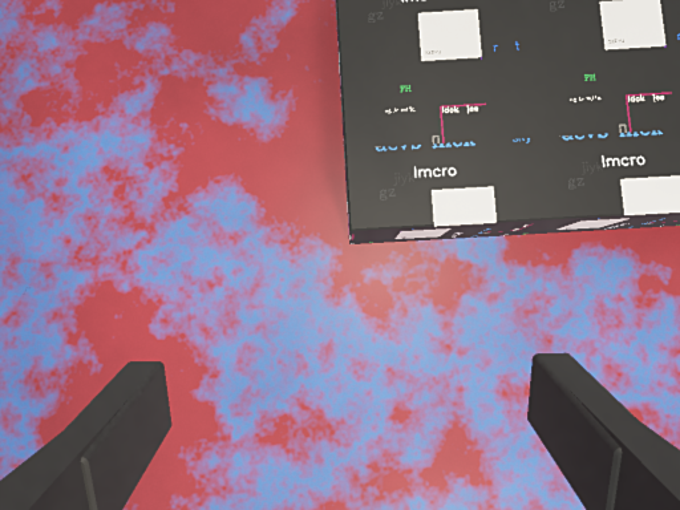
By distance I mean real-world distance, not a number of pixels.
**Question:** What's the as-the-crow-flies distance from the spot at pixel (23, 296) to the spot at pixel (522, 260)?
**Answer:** approximately 0.28 m

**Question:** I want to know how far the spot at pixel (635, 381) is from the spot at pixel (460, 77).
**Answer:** approximately 0.186 m

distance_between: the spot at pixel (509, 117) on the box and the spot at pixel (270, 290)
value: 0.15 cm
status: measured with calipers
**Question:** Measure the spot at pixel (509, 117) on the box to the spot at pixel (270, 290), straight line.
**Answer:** That 0.15 cm doesn't fit this picture. I'd estimate 0.15 m.

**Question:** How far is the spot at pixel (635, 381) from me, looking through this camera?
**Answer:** approximately 0.249 m

